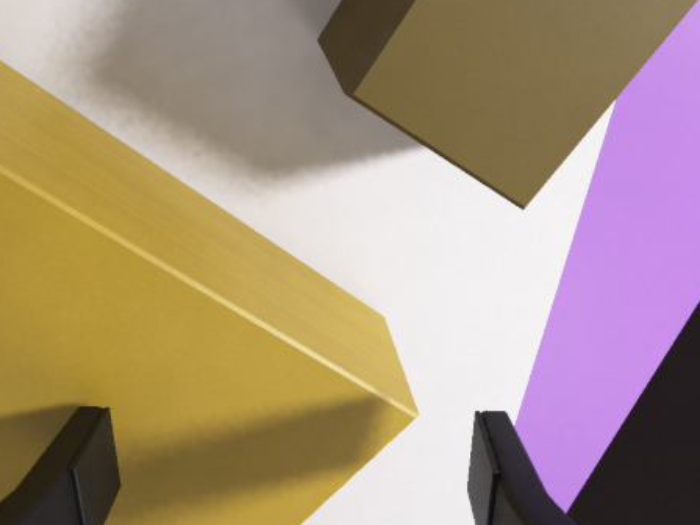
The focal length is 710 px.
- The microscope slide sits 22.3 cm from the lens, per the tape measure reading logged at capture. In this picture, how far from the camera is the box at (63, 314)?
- 13.5 cm
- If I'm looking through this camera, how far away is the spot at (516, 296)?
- 20.5 cm
